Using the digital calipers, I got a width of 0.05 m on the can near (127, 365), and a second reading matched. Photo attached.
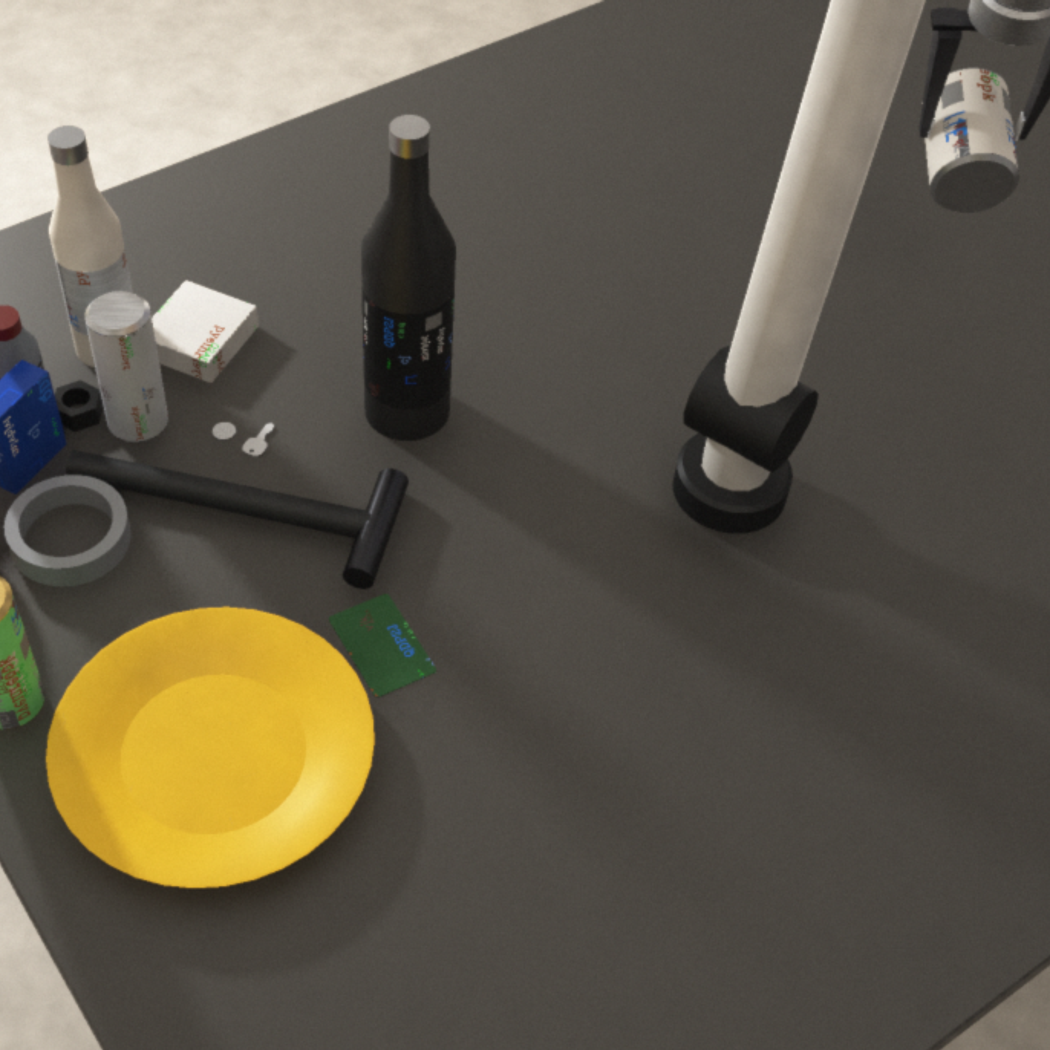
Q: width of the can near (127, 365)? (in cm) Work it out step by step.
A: Physical span = 5.0 cm (as stated)
No estimate is needed, so the answer is 5.0 cm.
